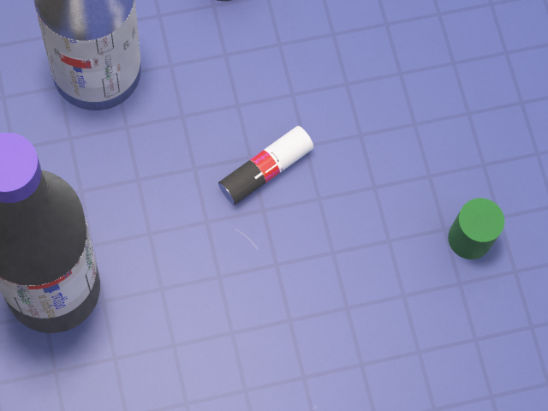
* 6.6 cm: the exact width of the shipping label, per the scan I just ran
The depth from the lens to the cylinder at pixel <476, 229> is 86.8 cm.
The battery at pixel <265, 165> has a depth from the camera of 89.7 cm.
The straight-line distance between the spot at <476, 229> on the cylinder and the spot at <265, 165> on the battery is 14 cm.
